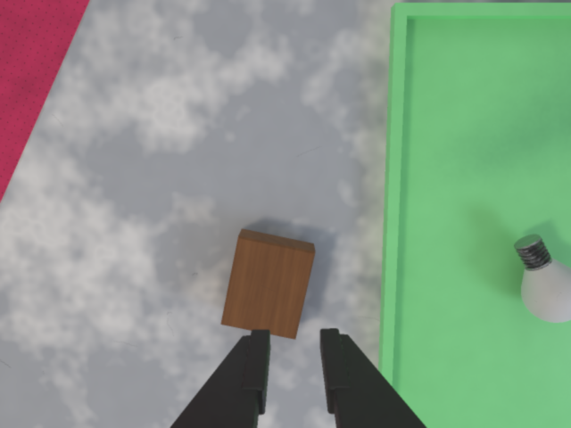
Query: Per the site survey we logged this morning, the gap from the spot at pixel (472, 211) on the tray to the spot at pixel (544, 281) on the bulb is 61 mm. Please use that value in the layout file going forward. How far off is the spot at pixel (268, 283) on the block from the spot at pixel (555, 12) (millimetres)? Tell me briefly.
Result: 241 mm
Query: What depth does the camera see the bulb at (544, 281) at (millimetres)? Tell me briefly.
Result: Depth: 314 mm.
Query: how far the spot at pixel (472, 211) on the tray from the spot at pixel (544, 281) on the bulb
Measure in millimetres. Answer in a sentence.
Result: I get 61 mm.
